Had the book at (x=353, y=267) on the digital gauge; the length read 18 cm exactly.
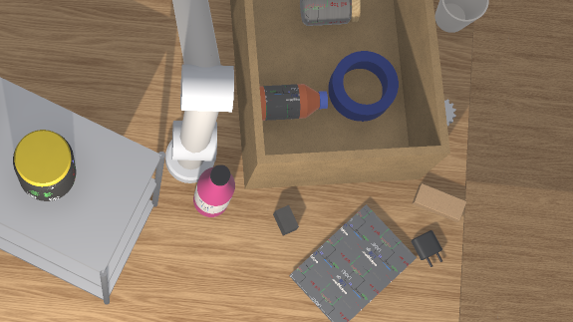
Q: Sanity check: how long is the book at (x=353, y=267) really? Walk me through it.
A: Real size = 18.0 cm (as stated)
There's nothing to calculate: the length is 18.0 cm.
